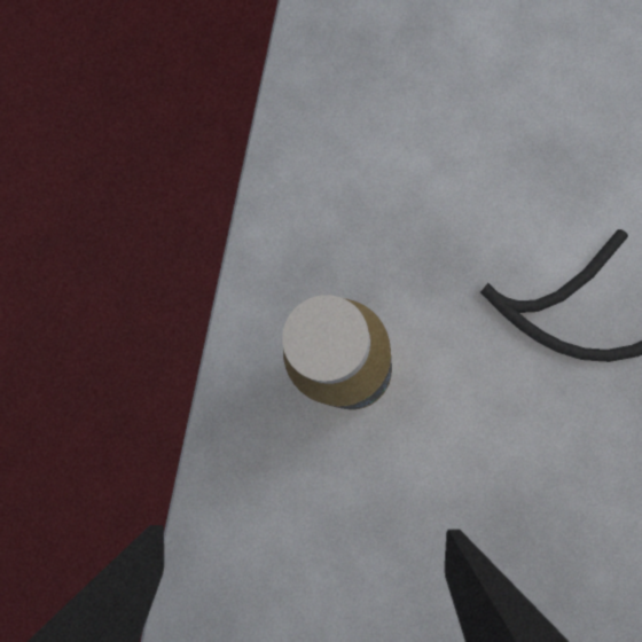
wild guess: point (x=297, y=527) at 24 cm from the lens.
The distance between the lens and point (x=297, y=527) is 31 cm.
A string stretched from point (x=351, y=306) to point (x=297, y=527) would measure 16 cm.
